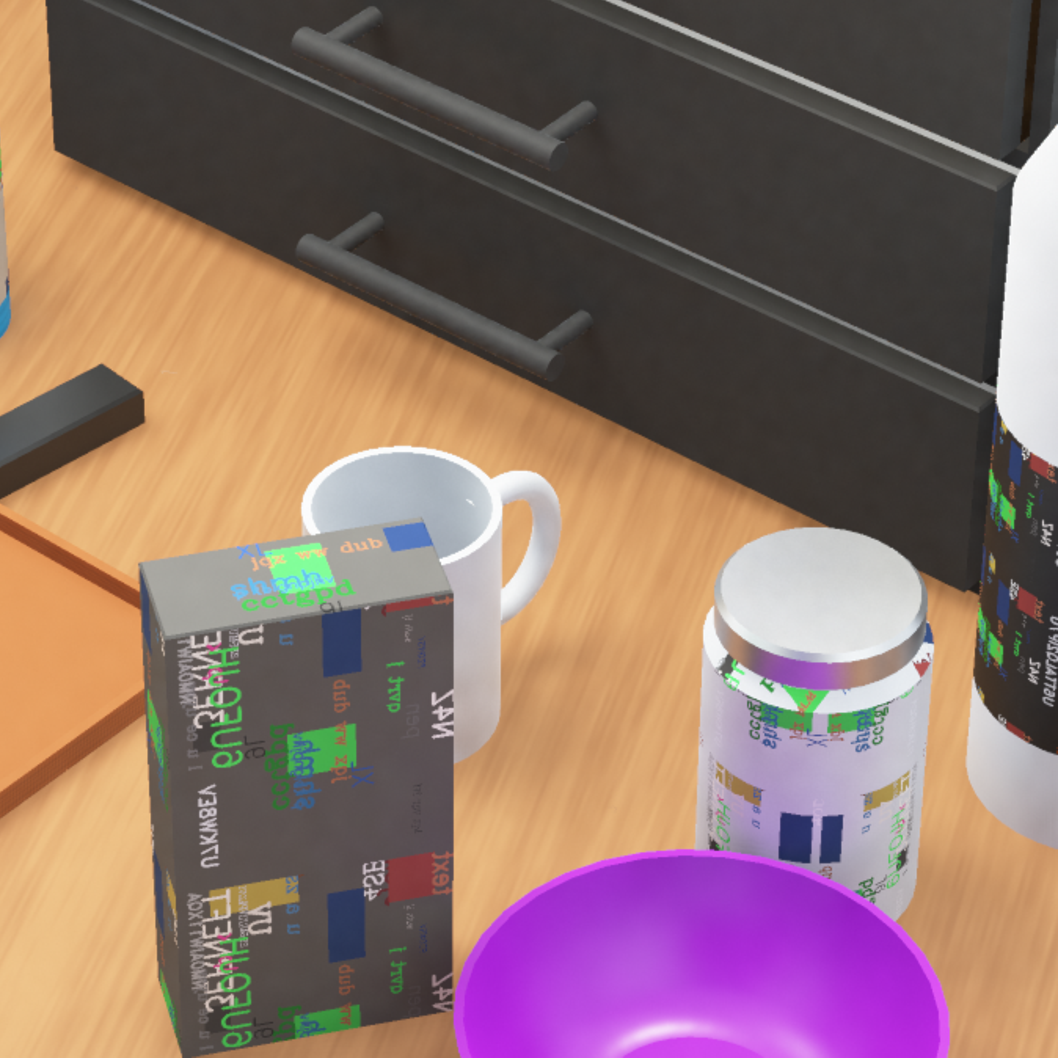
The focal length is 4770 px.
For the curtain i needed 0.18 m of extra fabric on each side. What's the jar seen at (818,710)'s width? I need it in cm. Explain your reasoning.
Distance from the camera ≈ 151.0 cm
Edges: (700, 712), (926, 729)
Size in the image = √((926 − 700)² + (729 − 712)²) = 227 px
Actual size = distance from the camera × size in the image / focal length = 151.0 × 227 / 4770 = 7.2 cm
